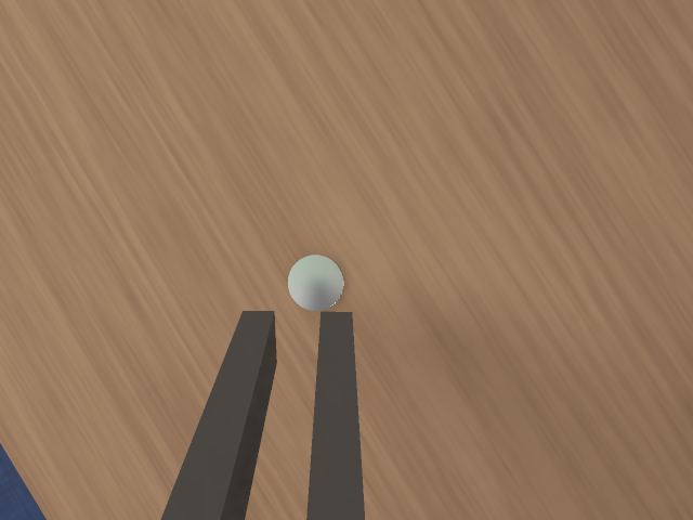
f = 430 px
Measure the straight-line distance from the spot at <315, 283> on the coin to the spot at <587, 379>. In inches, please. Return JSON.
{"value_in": 4.3}
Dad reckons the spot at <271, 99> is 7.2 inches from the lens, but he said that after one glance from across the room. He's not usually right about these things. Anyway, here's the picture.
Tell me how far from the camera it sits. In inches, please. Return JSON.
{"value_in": 6.8}
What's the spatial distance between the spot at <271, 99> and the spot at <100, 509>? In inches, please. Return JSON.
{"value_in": 7.3}
